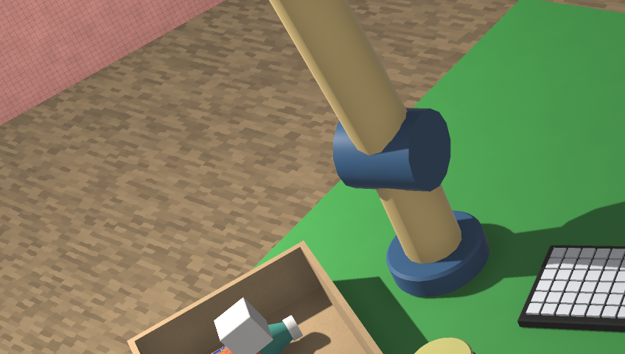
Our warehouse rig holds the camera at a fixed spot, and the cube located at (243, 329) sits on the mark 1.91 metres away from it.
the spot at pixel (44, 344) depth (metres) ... 3.84
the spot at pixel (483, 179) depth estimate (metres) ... 2.13
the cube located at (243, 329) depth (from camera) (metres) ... 1.91
